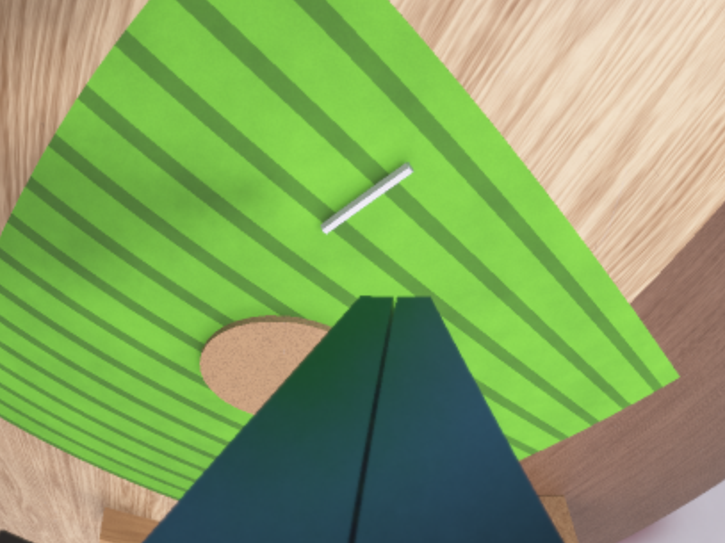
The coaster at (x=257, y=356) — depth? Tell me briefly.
The scene depth at the coaster at (x=257, y=356) is 0.26 m.

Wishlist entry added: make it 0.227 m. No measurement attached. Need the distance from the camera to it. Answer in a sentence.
In camera coordinates, the coaster at (x=257, y=356) has a depth of 0.26 m.

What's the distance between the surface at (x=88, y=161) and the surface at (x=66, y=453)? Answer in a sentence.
From the surface at (x=88, y=161) to the surface at (x=66, y=453) it is 0.301 m.

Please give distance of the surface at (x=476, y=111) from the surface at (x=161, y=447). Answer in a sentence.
The direct distance between the surface at (x=476, y=111) and the surface at (x=161, y=447) works out to 0.32 m.

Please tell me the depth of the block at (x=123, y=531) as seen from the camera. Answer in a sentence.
In camera coordinates, the block at (x=123, y=531) has a depth of 0.442 m.

